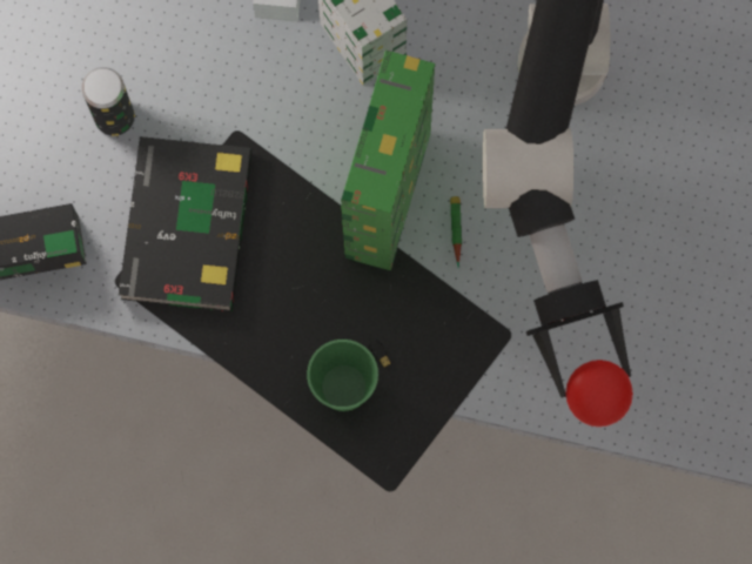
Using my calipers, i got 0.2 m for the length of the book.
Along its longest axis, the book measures 0.2 m.
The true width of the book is 0.13 m.
